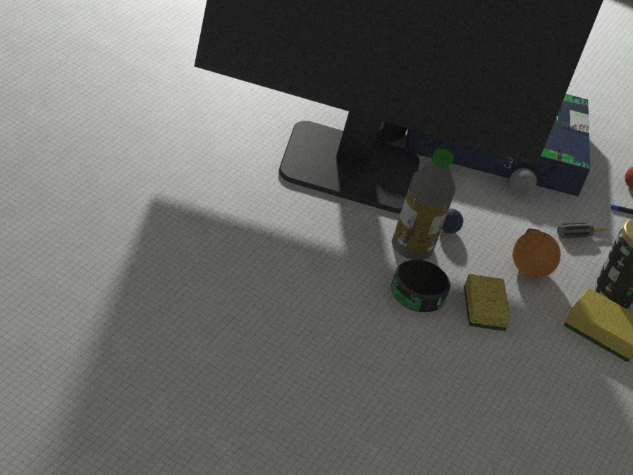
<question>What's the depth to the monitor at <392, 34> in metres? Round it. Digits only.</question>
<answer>2.1</answer>
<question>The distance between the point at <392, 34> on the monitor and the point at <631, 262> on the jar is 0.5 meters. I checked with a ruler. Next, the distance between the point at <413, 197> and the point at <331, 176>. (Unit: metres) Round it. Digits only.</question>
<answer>0.2</answer>
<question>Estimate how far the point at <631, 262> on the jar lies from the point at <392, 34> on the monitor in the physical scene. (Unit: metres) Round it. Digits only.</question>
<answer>0.5</answer>
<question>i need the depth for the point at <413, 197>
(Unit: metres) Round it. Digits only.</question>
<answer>2.1</answer>
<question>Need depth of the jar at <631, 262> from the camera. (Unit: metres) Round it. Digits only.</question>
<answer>2.1</answer>
